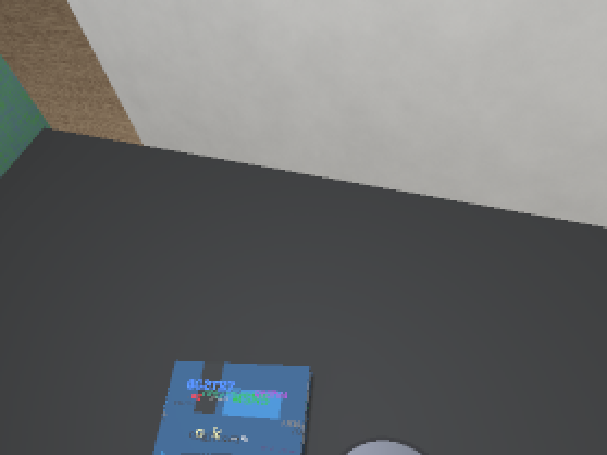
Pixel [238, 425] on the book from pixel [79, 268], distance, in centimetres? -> 31.4 cm
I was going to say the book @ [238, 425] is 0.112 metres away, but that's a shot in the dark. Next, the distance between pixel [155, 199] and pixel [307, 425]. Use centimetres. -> 37 cm
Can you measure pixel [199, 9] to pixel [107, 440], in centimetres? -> 60.2 cm
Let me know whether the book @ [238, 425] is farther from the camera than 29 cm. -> Yes
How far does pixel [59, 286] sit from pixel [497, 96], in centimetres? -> 57.7 cm
